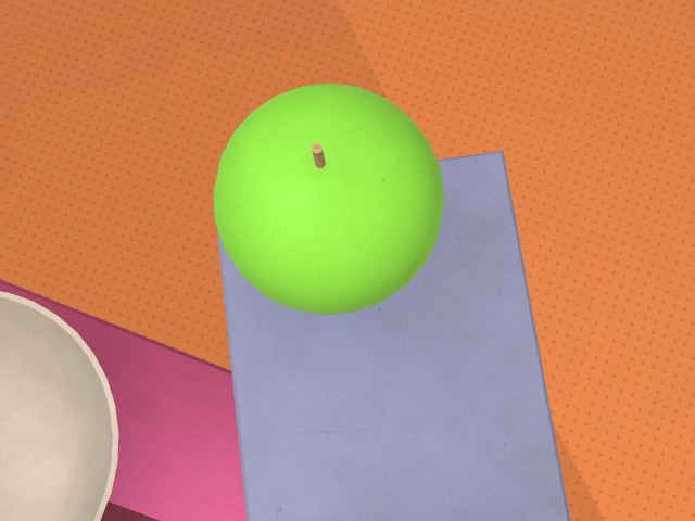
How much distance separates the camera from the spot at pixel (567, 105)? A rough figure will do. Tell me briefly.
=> It's roughly 151 cm from the lens.
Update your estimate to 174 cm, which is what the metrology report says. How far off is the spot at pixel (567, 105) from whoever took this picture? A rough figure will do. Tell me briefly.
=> 174 cm.
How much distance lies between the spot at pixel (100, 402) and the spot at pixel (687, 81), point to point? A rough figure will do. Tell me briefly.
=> I get 141 cm.
